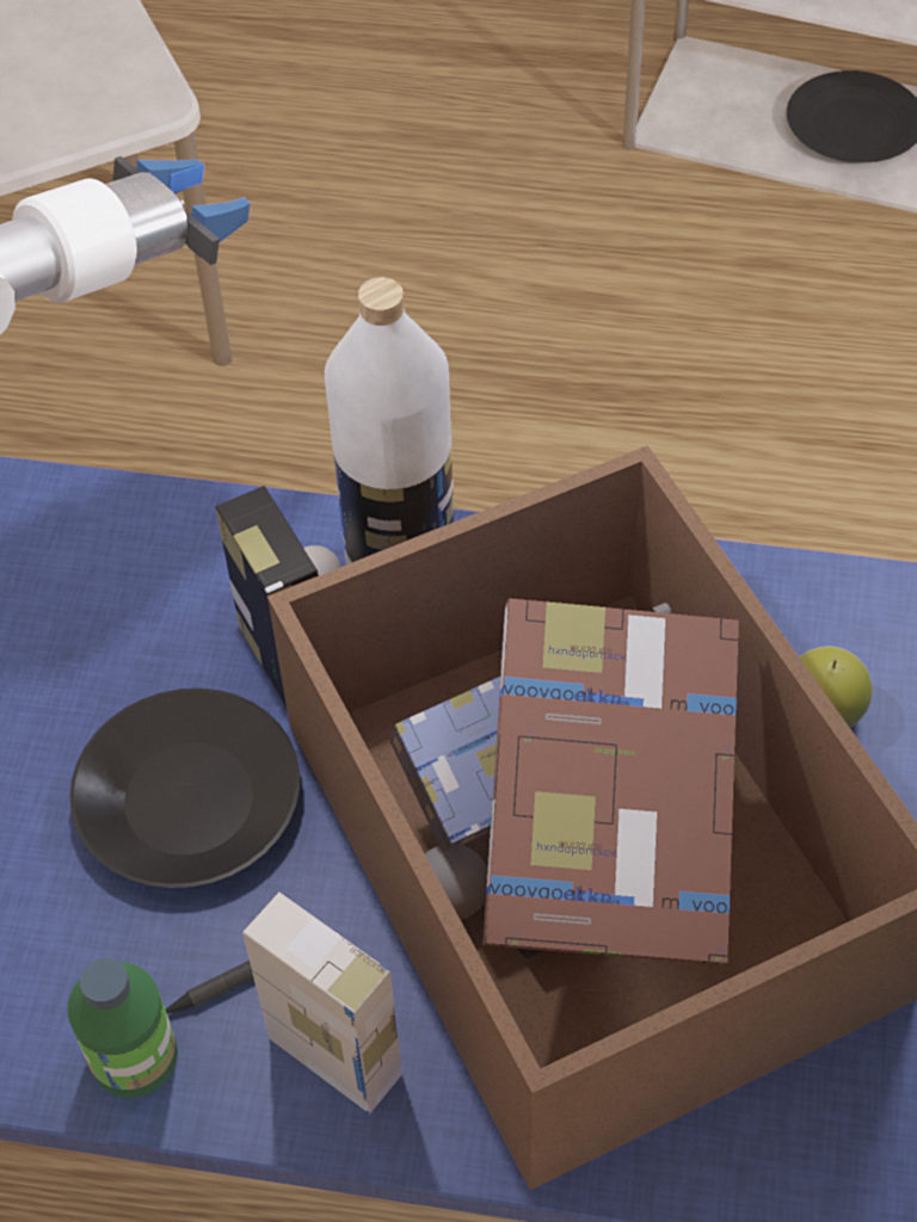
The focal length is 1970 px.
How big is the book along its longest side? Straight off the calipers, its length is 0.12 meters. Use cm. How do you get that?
Real size = 12.0 cm (as stated)
No estimate is needed, so the answer is 12.0 cm.
